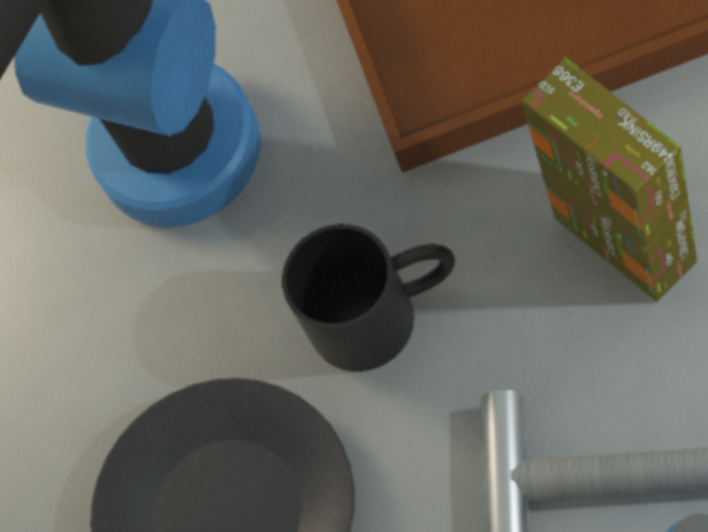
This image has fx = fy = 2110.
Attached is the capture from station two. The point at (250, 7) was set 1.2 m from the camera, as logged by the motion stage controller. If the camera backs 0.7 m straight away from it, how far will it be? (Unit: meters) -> Going by the figure you gave, it's 1.9 m.
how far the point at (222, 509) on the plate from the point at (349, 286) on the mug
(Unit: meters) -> I get 0.14 m.
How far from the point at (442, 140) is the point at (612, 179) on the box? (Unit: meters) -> 0.17 m
